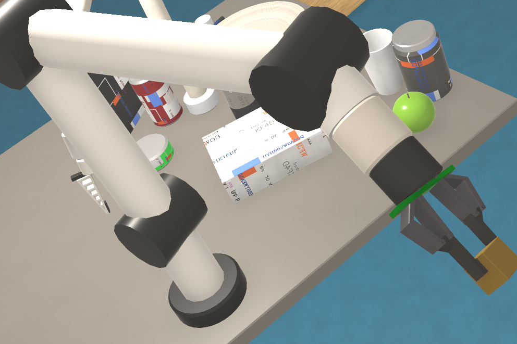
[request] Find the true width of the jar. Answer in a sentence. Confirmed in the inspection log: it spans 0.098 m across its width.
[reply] Measured across, the jar comes to 0.098 m.
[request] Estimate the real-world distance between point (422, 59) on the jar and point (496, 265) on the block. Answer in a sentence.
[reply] In the real scene, point (422, 59) on the jar and point (496, 265) on the block are separated by 0.797 m, point to point.
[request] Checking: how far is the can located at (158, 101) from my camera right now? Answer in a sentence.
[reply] Relative to the camera, the can located at (158, 101) sits at a depth of 2.02 m.
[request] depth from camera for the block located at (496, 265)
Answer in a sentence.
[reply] The depth at the block located at (496, 265) is 0.965 m.
